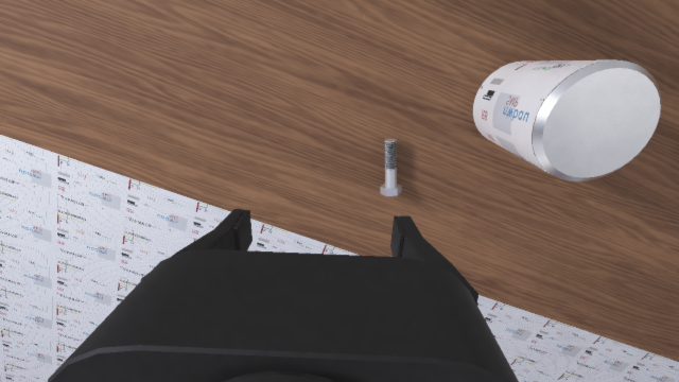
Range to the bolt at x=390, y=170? 300 mm.
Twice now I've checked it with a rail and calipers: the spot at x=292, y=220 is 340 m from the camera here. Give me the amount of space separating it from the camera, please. About 342 mm, going by the photo. Is 340 m a typo?
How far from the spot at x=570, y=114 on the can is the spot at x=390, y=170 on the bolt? 148 mm.
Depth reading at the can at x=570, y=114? 183 mm.
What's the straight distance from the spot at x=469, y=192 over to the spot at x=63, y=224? 1595 mm.
